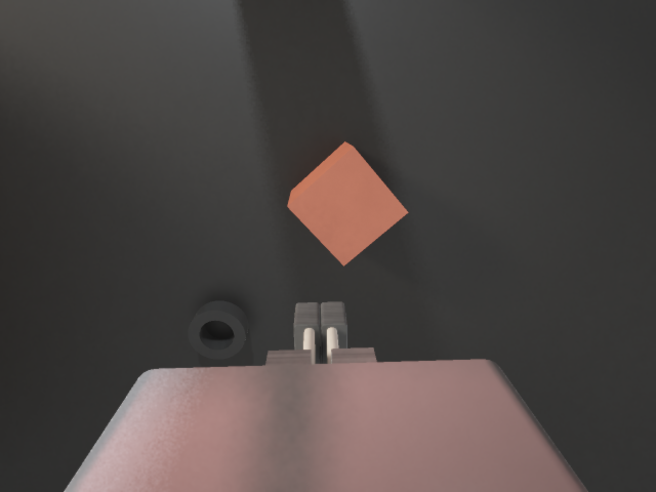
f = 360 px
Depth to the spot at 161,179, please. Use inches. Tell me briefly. Roughly 12.2 inches from the viewpoint.
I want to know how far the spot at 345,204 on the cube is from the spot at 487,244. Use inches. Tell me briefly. Roughly 6.4 inches in a straight line.
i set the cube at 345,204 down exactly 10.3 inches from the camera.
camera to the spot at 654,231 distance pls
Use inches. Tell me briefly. That's 13.7 inches.
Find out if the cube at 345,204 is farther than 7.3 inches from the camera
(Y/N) Y
